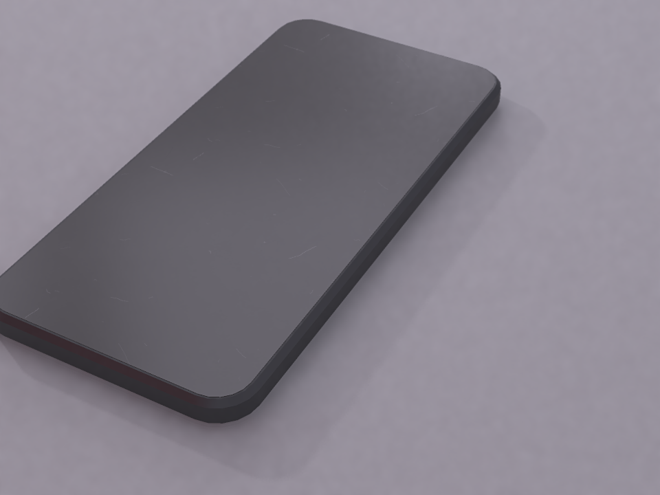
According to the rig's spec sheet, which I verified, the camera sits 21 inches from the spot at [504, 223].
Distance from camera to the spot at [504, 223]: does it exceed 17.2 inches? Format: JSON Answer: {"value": true}
